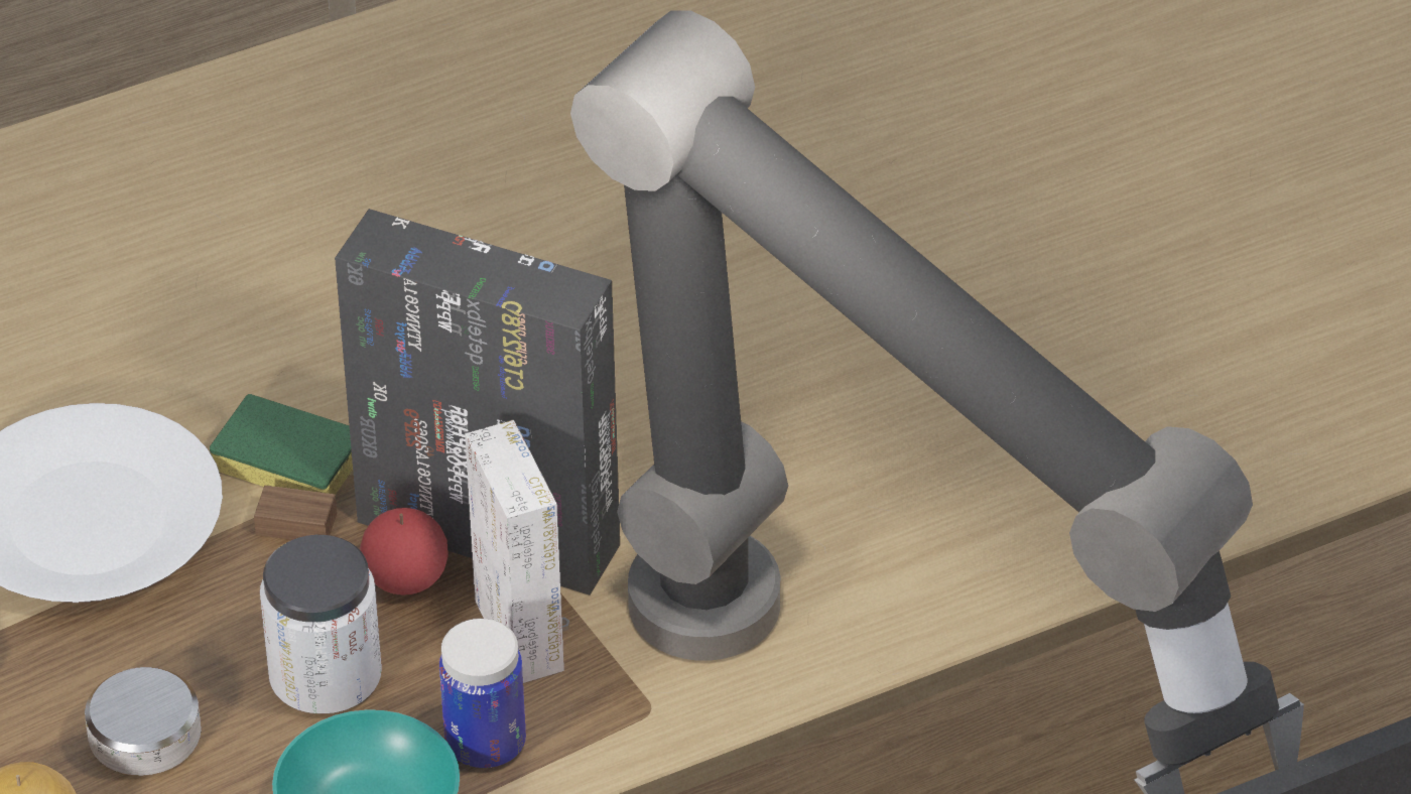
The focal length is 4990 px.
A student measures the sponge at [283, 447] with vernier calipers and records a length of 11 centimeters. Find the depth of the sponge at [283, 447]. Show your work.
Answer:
Actual size ≈ 11.0 cm (your figure)
Edges: (221, 428), (351, 470)
Apparent size = sqrt((351 - 221)^2 + (470 - 428)^2) = 137 px
Depth = focal length * actual size / apparent size = 4990 * 11.0 / 137 = 400.7 cm
